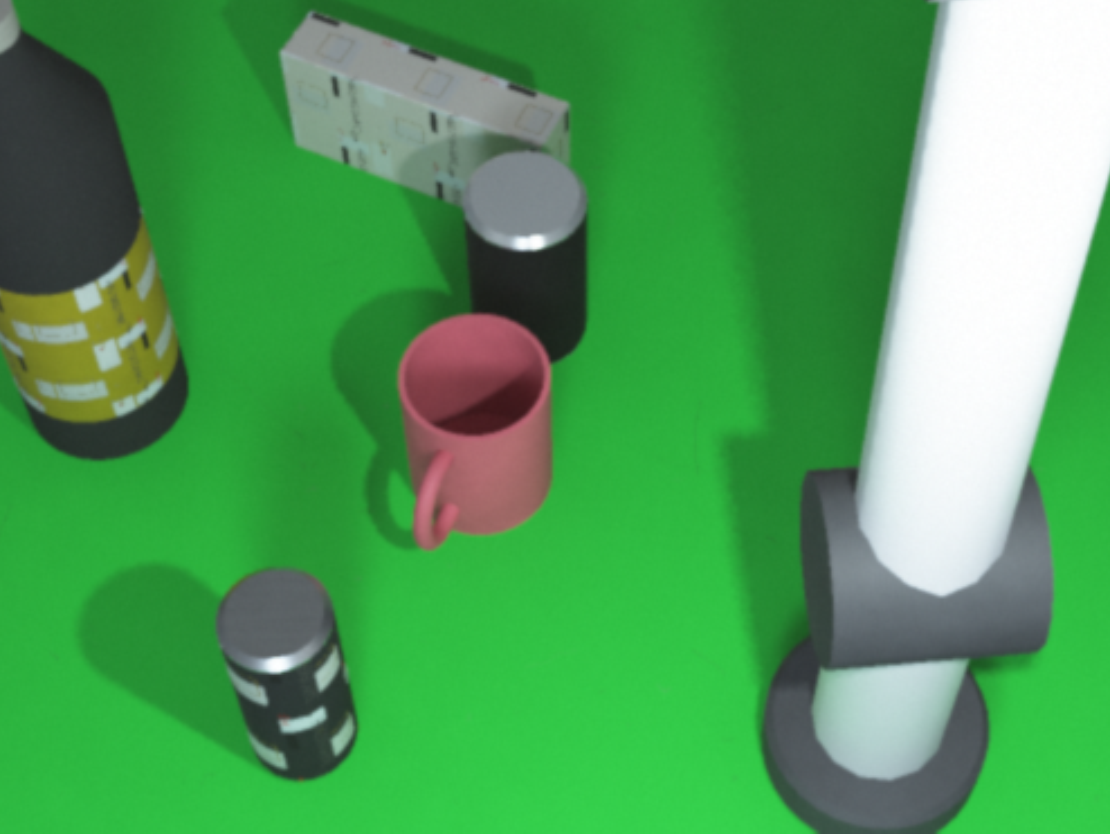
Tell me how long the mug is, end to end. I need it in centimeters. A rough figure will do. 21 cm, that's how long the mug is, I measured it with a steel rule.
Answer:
21
